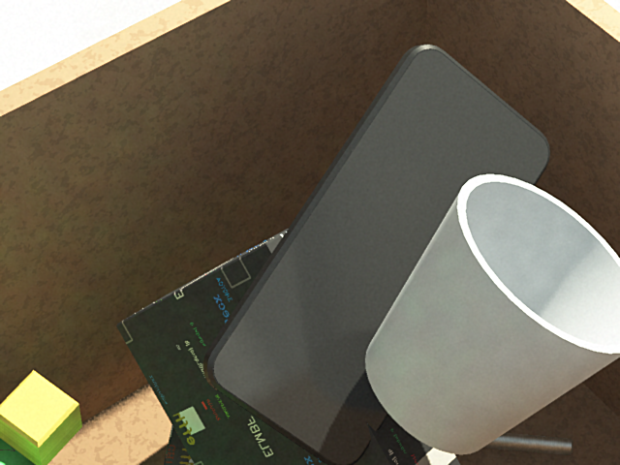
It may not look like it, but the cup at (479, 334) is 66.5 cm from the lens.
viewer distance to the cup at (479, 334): 66.5 cm
